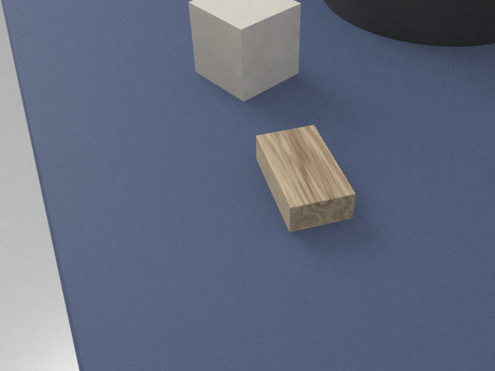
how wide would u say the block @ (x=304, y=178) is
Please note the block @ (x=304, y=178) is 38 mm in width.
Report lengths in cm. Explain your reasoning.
Real size = 3.8 cm (given)
So the width is 3.8 cm.
